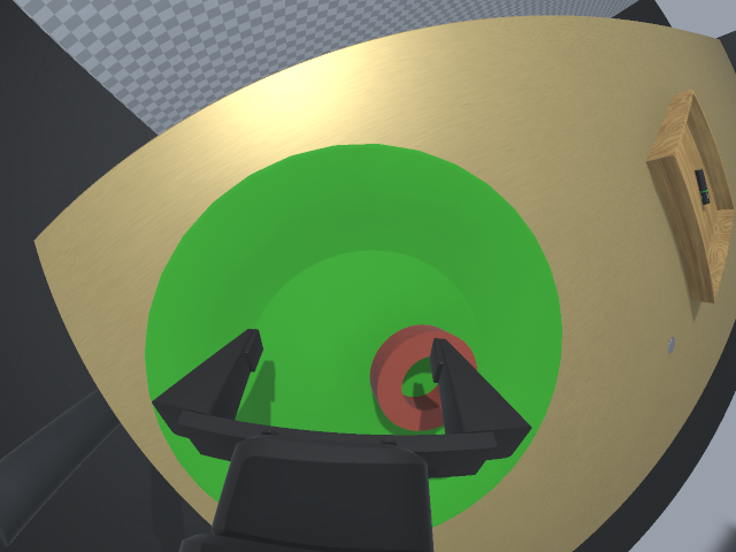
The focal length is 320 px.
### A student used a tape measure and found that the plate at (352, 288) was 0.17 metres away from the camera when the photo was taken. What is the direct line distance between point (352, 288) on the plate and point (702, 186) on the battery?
0.503 metres.

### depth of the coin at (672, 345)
0.253 metres.

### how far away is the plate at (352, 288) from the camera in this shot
0.17 metres.

